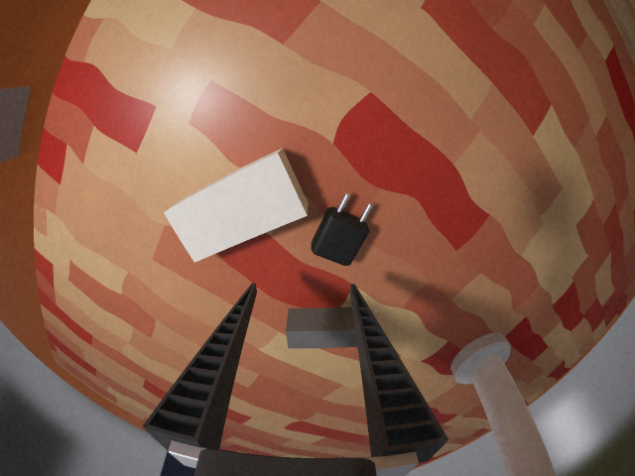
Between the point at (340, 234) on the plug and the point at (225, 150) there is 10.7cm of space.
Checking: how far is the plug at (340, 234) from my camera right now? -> That's 19.3cm.
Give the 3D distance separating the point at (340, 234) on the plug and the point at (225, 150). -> I'll go with the given 10.7cm.
